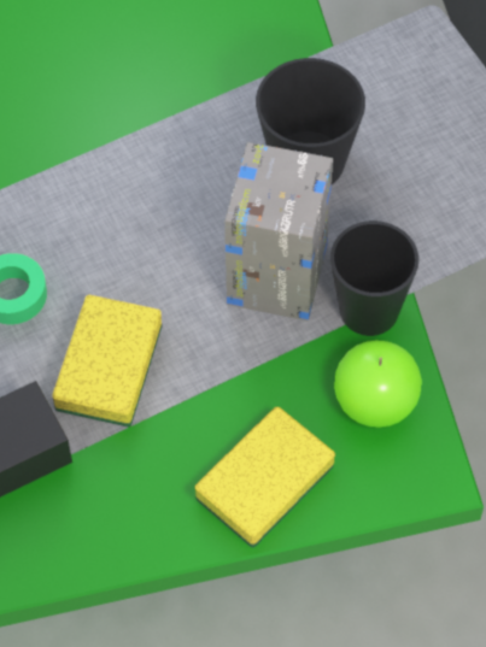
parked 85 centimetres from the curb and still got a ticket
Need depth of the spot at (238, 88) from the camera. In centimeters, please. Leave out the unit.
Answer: 162
